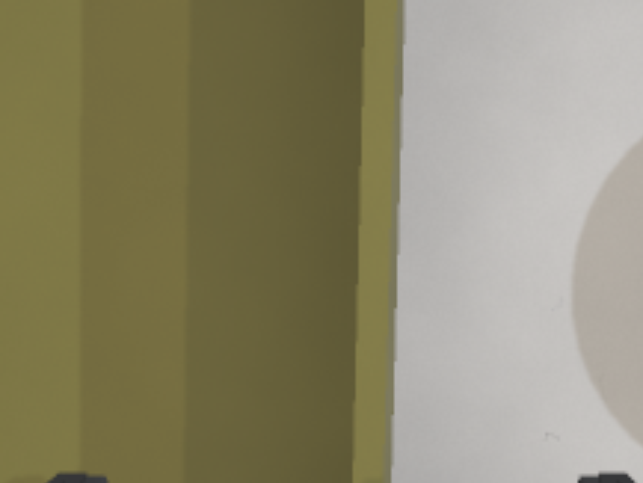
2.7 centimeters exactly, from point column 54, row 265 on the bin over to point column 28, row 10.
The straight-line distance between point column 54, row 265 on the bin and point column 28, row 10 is 2.7 centimeters.
